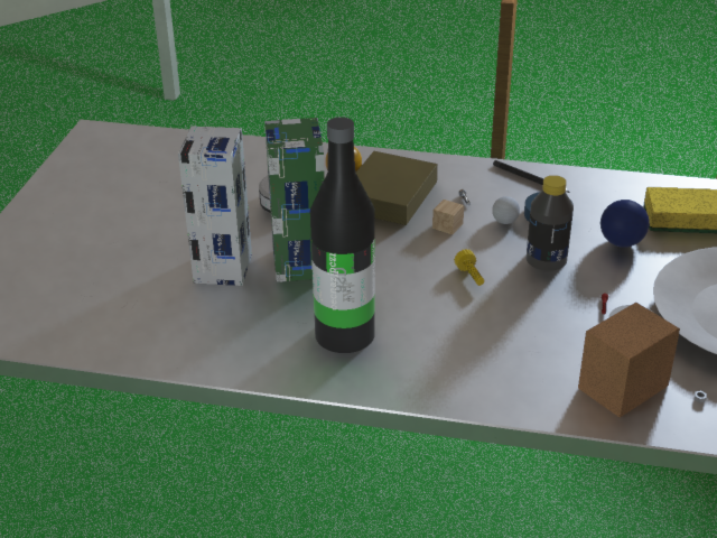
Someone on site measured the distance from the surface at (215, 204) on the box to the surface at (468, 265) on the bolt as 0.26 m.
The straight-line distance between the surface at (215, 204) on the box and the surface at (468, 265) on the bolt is 0.26 m.
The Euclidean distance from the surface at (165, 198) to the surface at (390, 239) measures 0.26 m.
